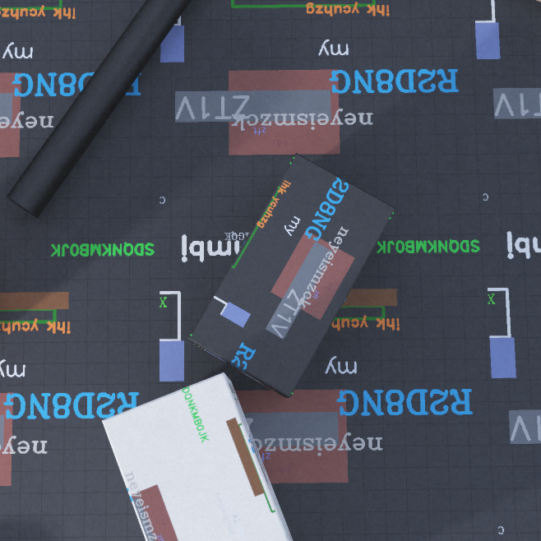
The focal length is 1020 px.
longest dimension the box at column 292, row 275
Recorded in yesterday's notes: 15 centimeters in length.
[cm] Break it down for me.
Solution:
Real size ≈ 15.0 cm (as stated)
Answer: 15.0 cm
